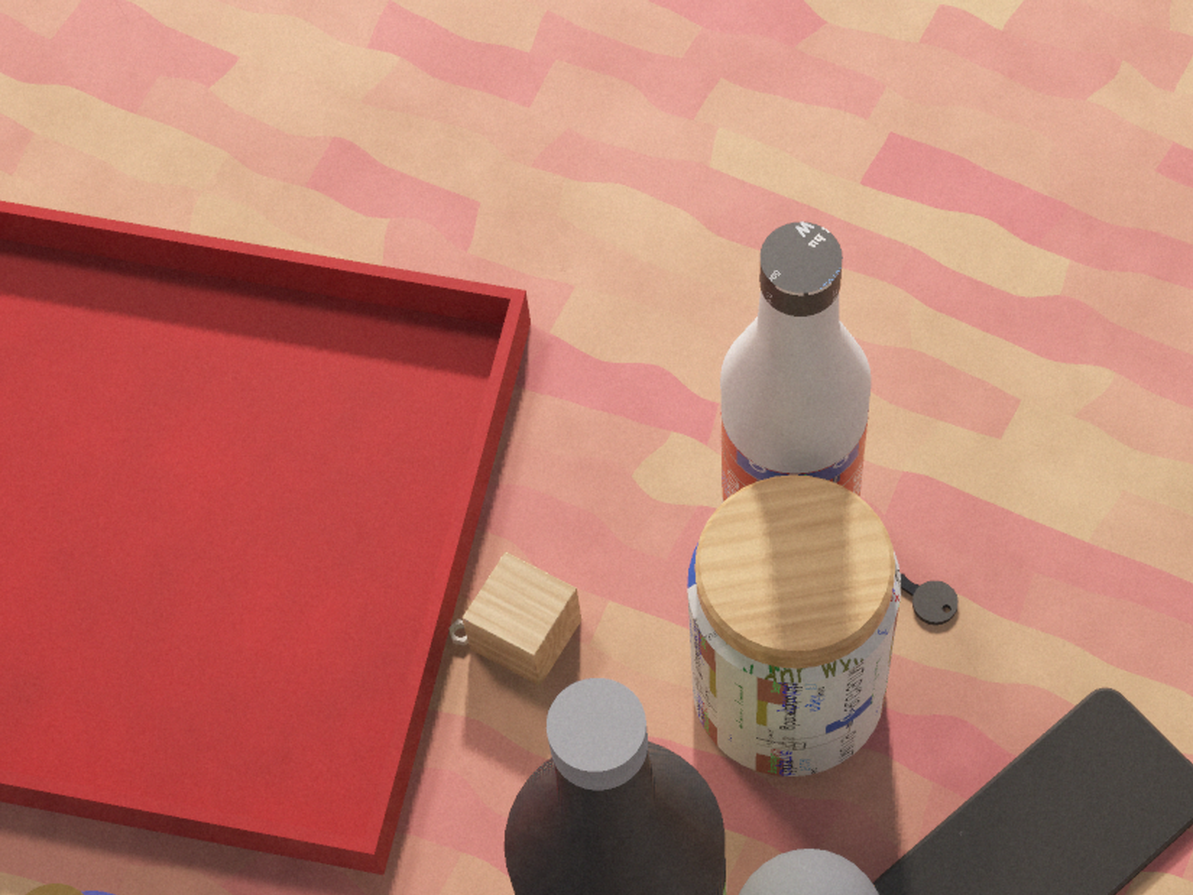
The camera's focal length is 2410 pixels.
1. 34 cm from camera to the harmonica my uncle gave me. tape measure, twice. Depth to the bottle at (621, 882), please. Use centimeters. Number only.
78.8
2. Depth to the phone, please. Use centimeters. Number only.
101
